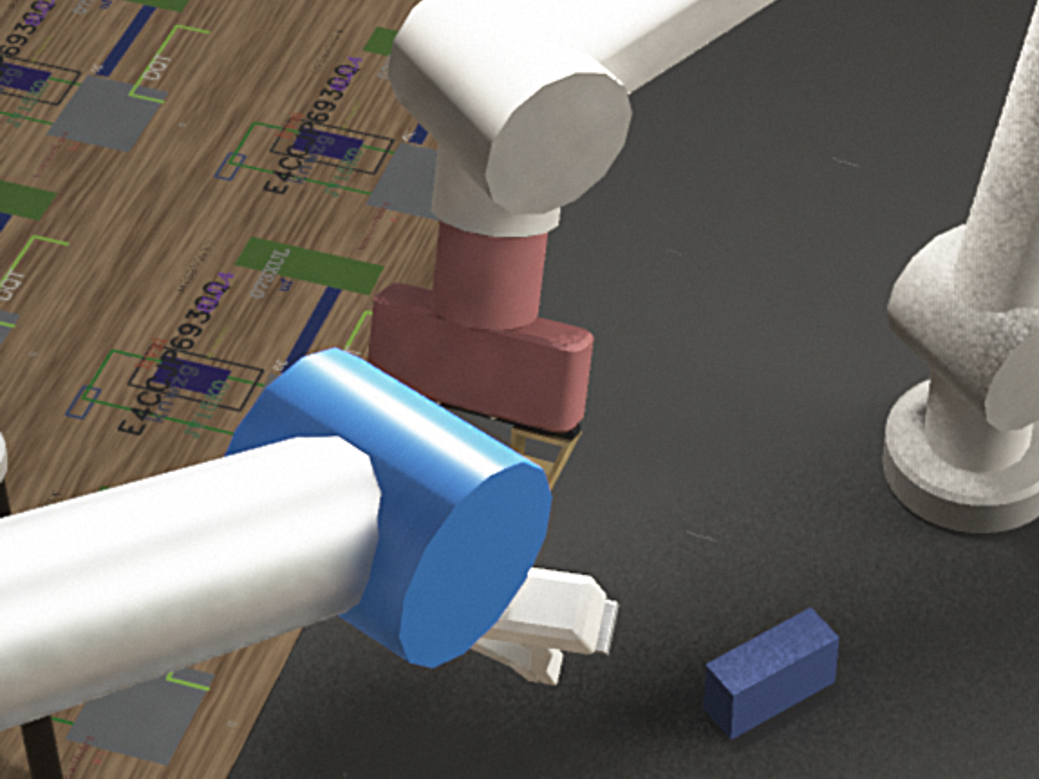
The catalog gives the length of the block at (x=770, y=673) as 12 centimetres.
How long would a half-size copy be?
6 centimetres
